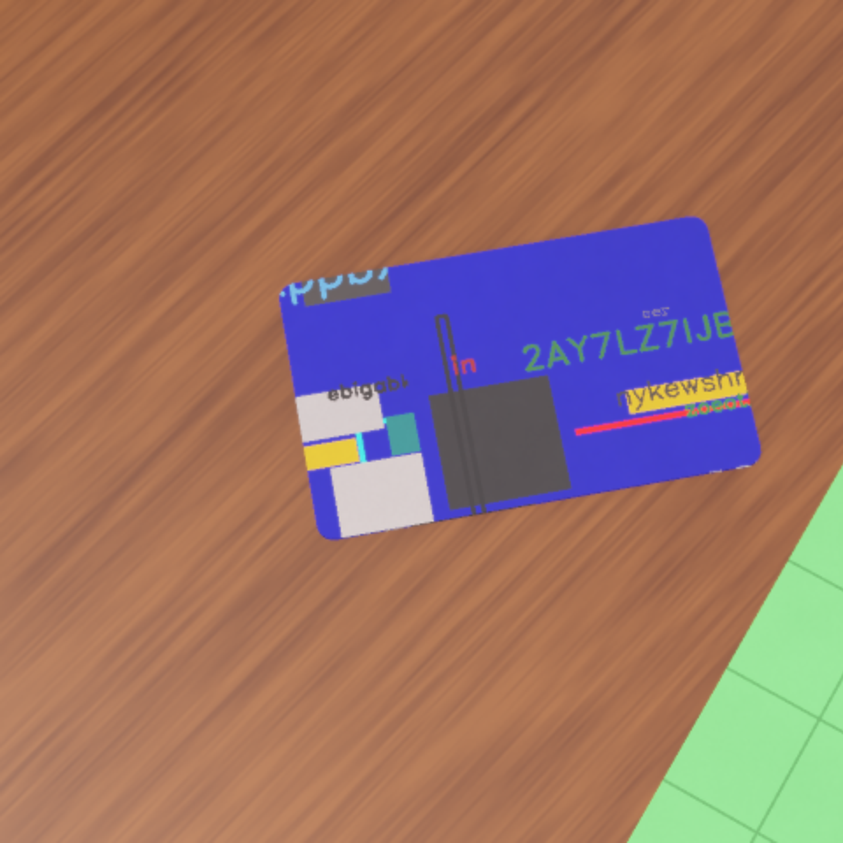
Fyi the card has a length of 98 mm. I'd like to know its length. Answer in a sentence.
Along its longest axis, the card measures 98 mm.

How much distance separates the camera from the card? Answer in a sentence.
The camera sees the card at a depth of 528 mm.

